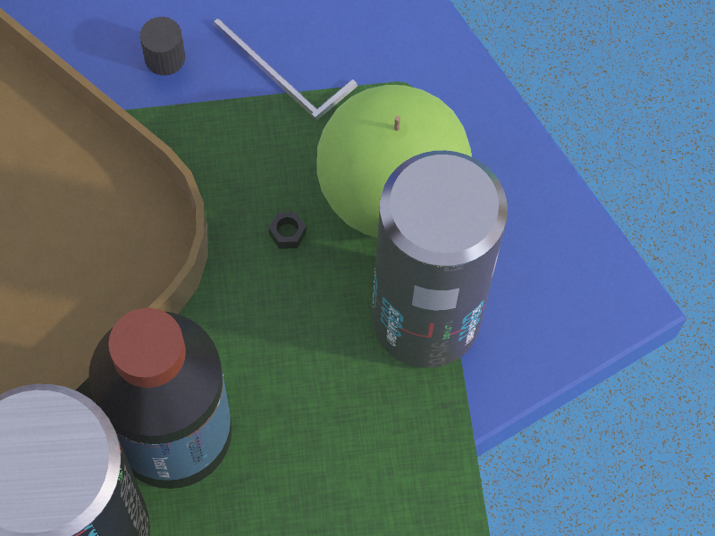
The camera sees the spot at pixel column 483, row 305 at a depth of 0.732 m.
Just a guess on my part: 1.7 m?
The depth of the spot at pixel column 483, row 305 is 0.732 m.
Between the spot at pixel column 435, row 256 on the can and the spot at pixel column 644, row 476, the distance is 1.071 m.
